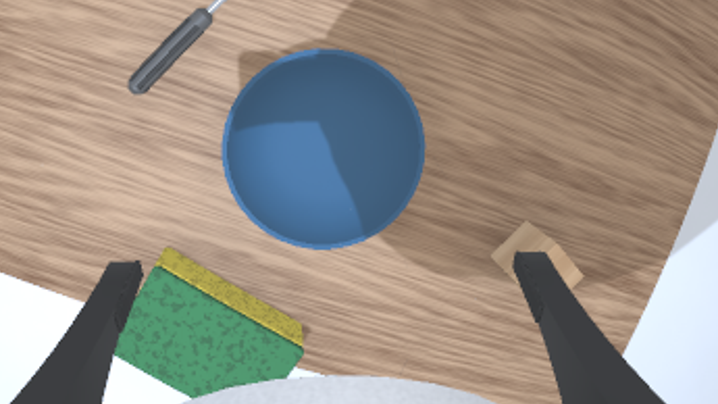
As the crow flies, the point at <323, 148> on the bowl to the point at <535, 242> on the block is 5.5 inches.
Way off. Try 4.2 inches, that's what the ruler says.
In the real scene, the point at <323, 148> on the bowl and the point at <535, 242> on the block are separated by 4.2 inches, point to point.
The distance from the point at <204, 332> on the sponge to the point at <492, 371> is 6.1 inches.
